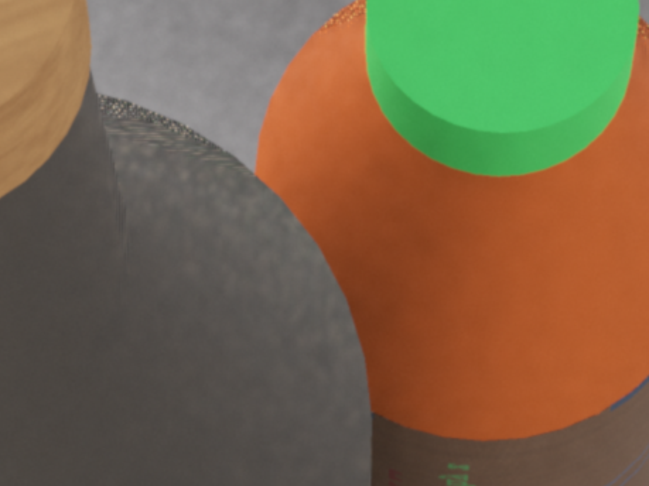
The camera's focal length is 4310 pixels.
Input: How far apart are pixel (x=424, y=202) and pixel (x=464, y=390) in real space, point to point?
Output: 3 centimeters.
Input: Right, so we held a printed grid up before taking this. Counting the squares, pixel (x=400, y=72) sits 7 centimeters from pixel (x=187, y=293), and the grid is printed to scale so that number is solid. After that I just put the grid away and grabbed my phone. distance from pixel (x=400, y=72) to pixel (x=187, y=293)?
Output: 7 centimeters.
